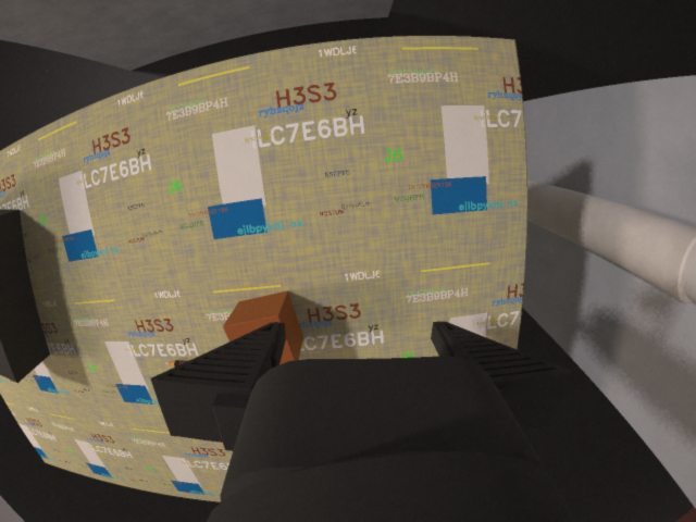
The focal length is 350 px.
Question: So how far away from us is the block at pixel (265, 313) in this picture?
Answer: It's 0.247 meters away.

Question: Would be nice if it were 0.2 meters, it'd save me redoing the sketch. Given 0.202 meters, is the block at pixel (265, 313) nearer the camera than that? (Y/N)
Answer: N

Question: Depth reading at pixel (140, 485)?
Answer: It's 0.386 meters away.

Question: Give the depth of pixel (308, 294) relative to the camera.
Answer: I'd say 0.283 meters.

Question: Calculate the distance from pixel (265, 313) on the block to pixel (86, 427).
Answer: They're about 0.379 meters apart.

